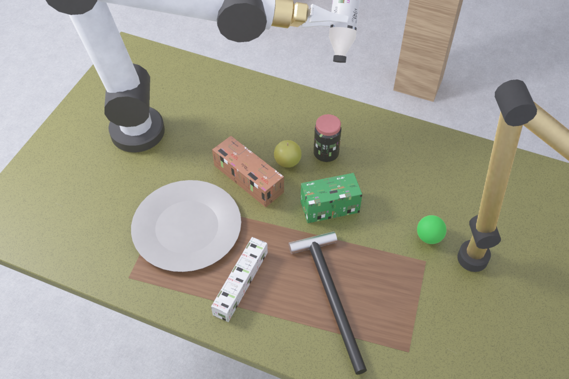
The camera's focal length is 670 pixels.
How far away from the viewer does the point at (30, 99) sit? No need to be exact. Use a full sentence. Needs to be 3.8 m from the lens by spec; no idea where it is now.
The point at (30, 99) sits 3 m from the camera.

